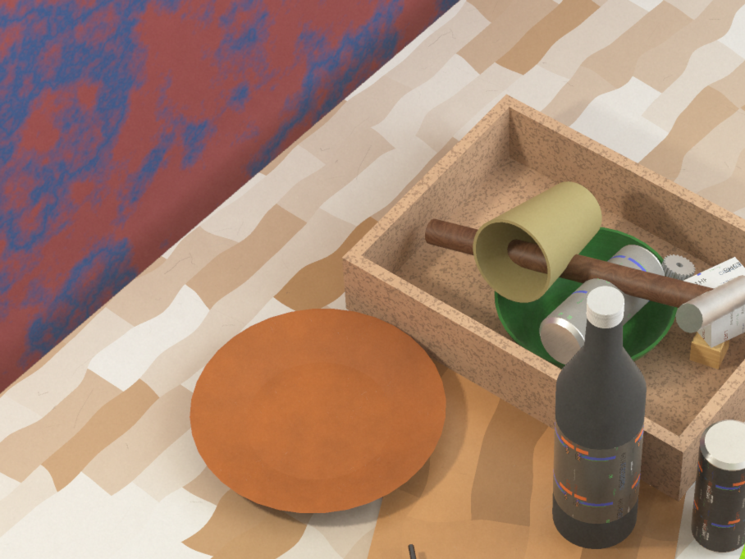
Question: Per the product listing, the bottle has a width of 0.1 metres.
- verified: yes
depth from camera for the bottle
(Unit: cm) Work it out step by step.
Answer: Physical span ≈ 10.0 cm, as given
Edge pixels: (554, 416), (643, 419)
Apparent span = √((643 - 554)² + (419 - 416)²) = 89 px
Focal length ≈ 2530 px
Depth = focal length · physical span / apparent span = 2530 · 10.0 / 89 = 284.3 cm
